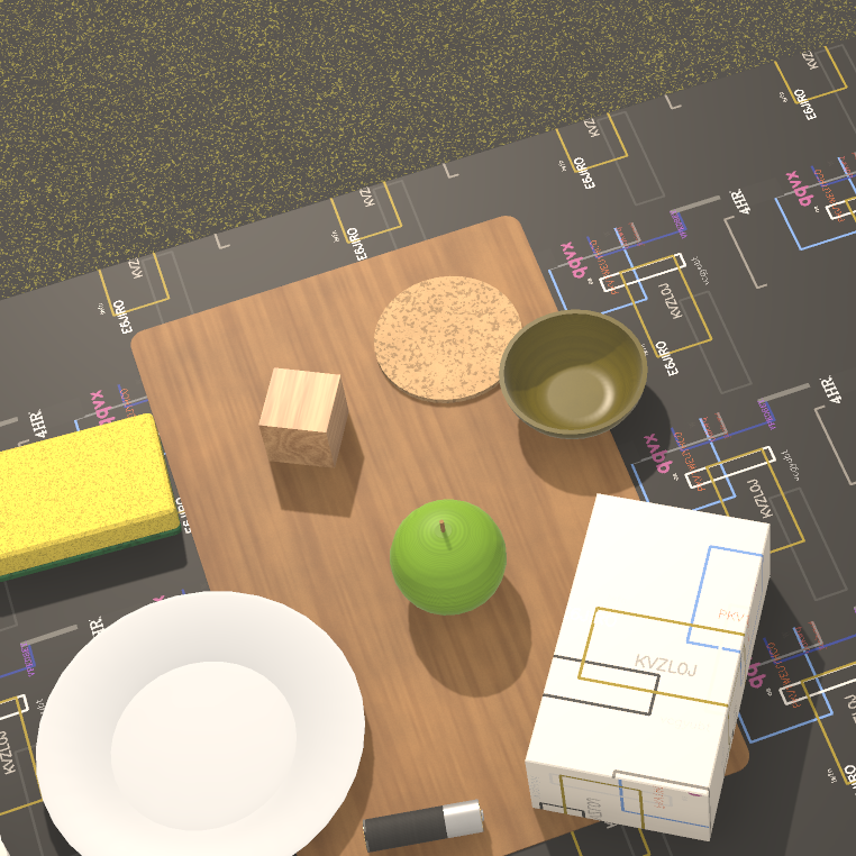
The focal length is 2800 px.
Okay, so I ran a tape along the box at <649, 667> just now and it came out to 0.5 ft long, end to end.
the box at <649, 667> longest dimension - 0.5 ft
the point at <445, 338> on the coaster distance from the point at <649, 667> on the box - 0.8 ft
